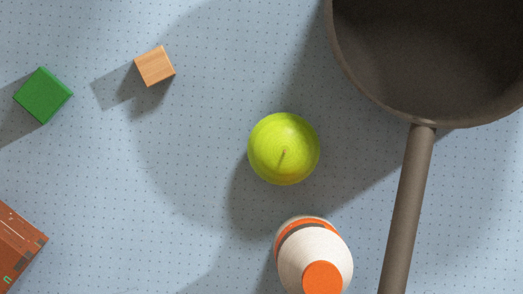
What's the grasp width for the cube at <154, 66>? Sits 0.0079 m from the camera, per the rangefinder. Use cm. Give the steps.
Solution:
0.0079 m can't be right, so I'll go by the picture.
Distance from the camera ≈ 144.9 cm
Opposite edges: (139, 73), (169, 59)
Size in pixels = √((169 − 139)² + (73 − 59)²) = 33 px
Focal length ≈ 1680 px
Real size = distance from the camera × size in pixels ÷ focal length = 144.9 × 33 ÷ 1680 = 2.8 cm
